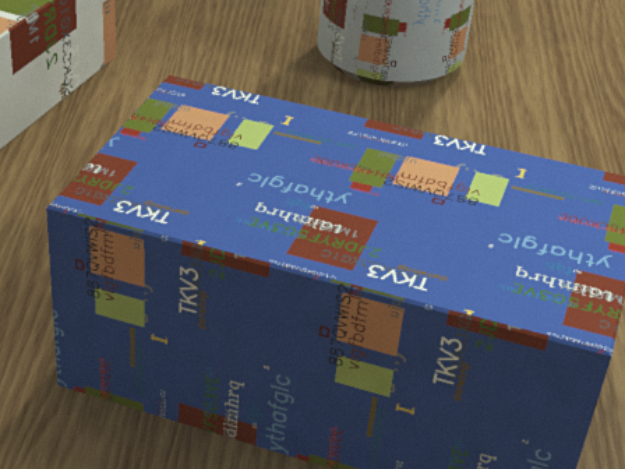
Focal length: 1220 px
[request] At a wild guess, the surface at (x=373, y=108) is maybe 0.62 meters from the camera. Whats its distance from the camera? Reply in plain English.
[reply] 0.541 meters from the camera.
